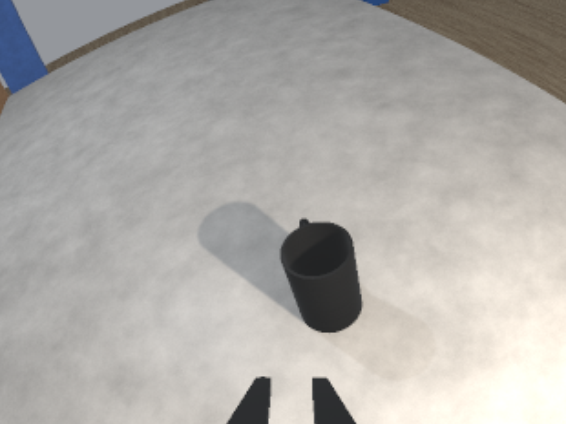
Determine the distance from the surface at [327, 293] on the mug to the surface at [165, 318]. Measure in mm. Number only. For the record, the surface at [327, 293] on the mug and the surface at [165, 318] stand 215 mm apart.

215

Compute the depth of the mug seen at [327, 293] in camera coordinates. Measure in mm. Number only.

379

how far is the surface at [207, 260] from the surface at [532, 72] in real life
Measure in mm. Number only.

2070

